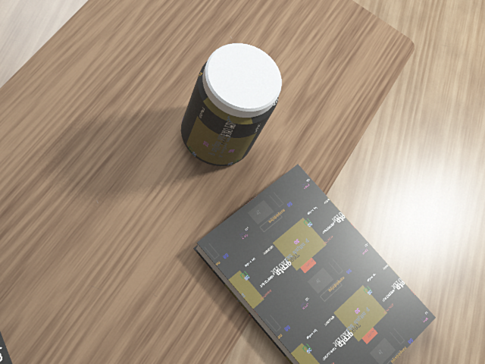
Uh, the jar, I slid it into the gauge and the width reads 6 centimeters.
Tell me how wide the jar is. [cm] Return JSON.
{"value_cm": 6}

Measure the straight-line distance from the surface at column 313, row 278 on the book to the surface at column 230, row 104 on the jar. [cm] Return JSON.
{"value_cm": 15}

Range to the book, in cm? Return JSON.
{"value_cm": 54}

